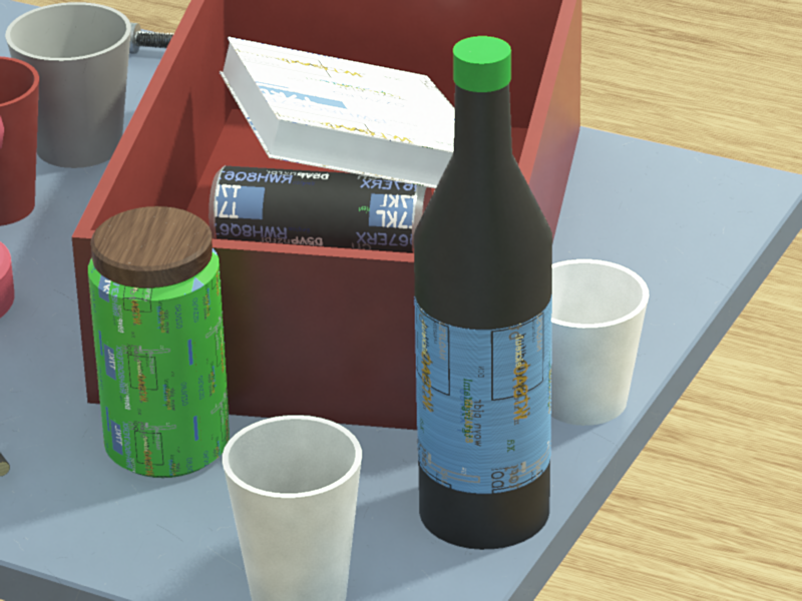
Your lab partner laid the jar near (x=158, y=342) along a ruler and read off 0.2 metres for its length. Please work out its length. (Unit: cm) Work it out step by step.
Real size = 20.0 cm (as stated)
There's nothing to calculate: the length is 20.0 cm.
